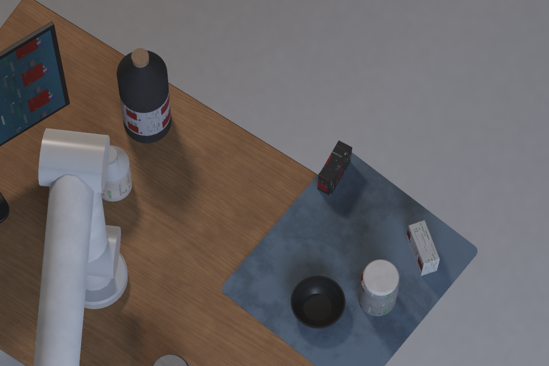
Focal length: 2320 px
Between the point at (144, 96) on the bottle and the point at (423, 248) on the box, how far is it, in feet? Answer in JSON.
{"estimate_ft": 1.8}

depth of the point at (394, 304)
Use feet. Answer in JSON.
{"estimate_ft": 13.5}

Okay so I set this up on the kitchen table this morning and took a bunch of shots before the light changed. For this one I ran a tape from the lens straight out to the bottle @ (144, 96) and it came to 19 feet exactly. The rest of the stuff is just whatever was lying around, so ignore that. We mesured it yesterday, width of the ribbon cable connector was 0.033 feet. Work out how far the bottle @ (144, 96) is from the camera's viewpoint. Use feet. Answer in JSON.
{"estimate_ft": 19}

